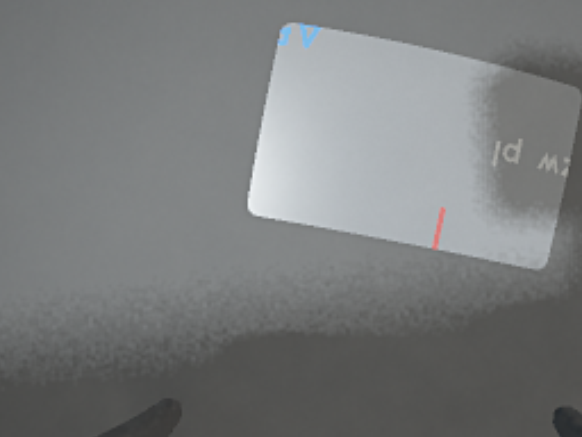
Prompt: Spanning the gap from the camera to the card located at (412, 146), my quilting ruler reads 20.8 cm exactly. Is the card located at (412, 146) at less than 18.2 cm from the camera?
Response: no

